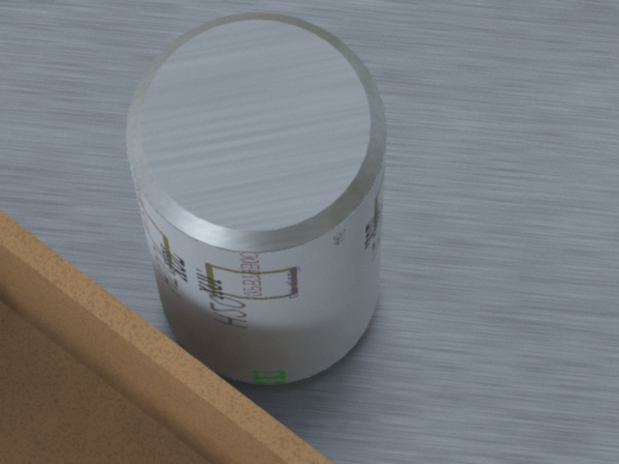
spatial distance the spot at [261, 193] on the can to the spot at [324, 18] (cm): 16.3
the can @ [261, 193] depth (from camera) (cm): 56.8
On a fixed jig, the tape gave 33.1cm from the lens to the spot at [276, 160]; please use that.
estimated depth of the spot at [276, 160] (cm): 33.1
